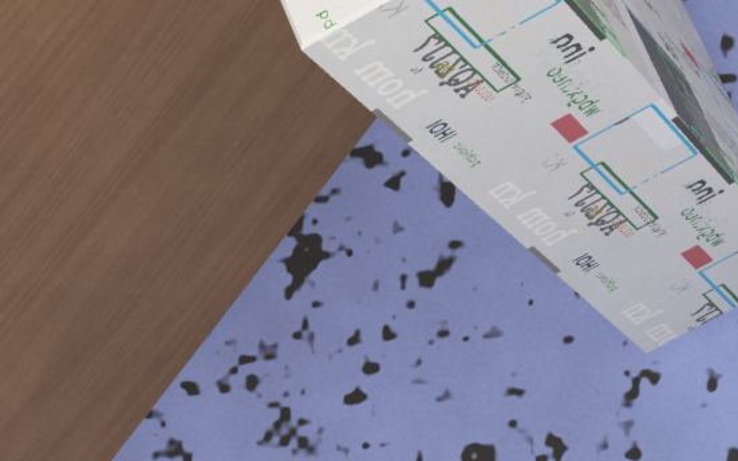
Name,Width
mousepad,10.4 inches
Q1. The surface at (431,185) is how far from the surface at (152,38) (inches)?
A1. 3.7 inches

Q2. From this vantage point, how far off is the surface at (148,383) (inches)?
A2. 28 inches

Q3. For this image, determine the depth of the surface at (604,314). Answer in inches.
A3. 25.6 inches

